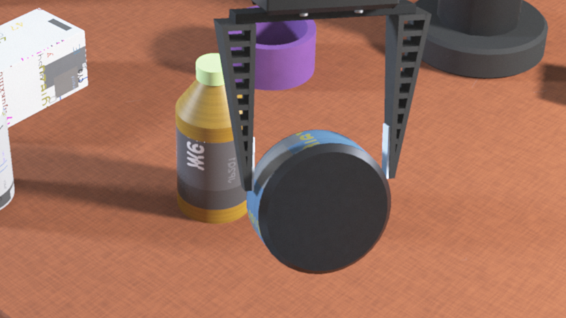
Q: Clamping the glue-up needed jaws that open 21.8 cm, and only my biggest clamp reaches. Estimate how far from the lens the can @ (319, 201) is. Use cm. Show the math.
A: Real size ≈ 8.8 cm
Edges: (267, 151), (368, 252)
Size in the image = √((368 − 267)² + (252 − 151)²) = 143 px
Focal length ≈ 1160 px
Depth = focal length × real size / size in the image = 1160 × 8.8 / 143 = 71.4 cm
